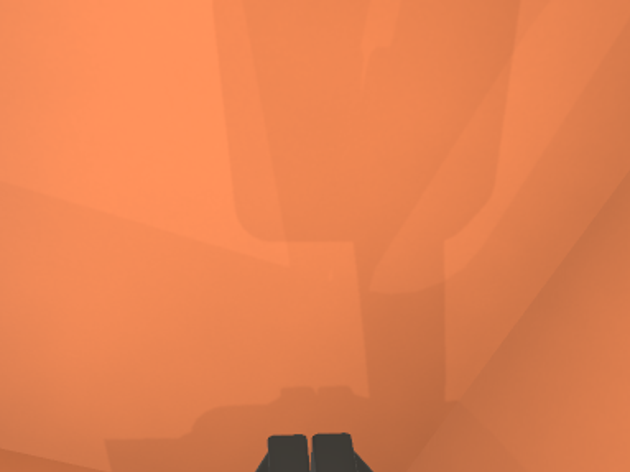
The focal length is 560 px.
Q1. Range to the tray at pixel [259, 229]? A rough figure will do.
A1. 4 in

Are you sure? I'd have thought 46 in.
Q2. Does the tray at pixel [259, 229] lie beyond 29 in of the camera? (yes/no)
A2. no

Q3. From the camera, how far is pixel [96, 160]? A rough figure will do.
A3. 3 in

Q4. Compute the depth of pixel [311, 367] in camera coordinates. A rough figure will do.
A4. 4 in

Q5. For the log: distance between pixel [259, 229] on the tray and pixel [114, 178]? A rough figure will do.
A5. 1 in

